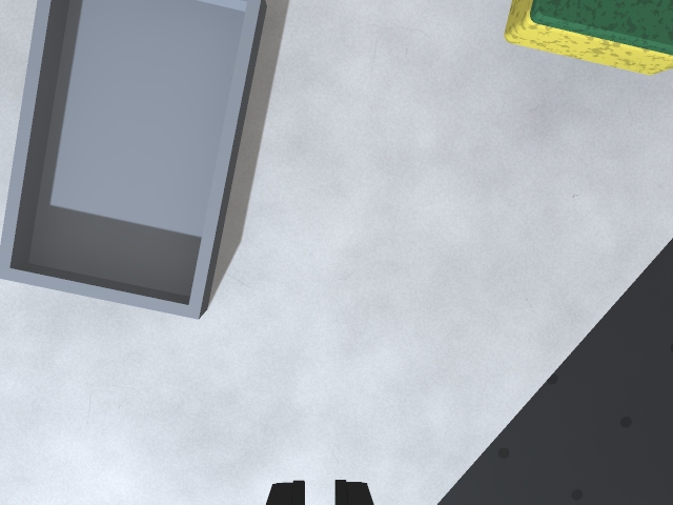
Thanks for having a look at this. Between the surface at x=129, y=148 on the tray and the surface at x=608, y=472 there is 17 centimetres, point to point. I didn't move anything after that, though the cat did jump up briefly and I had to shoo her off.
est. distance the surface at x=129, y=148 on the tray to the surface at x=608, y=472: 17 centimetres
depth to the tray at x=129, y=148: 15.6 centimetres
